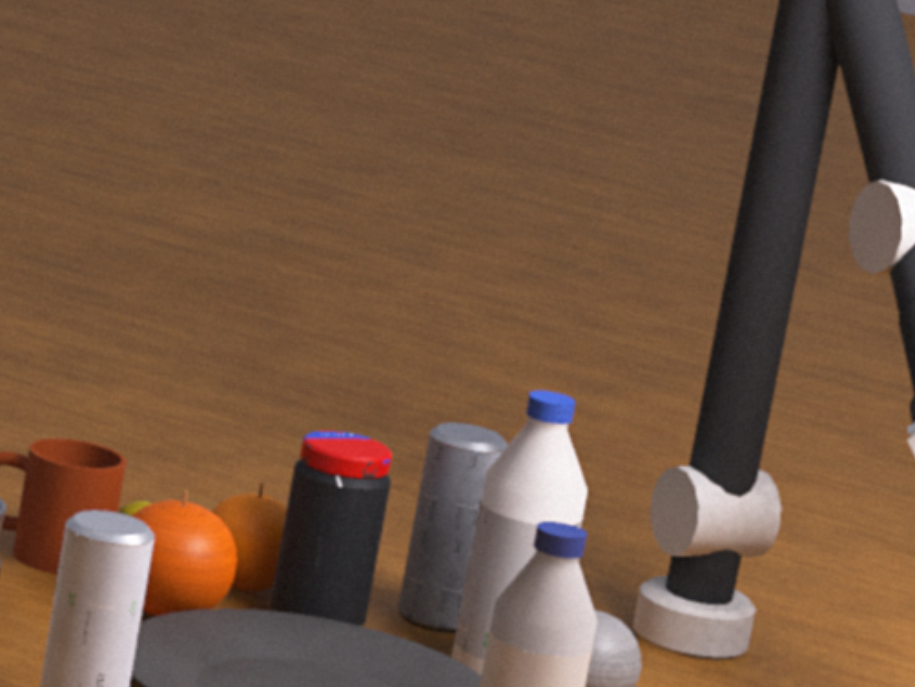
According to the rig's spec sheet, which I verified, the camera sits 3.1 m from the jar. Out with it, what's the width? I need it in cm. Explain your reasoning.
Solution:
Distance from the camera = 310.0 cm (as stated)
Edges: (284, 517), (380, 534)
Apparent size = sqrt((380 - 284)^2 + (534 - 517)^2) = 97 px
Focal length: about 4360 px
Real size = distance from the camera * apparent size / focal length = 310.0 * 97 / 4360 = 6.9 cm
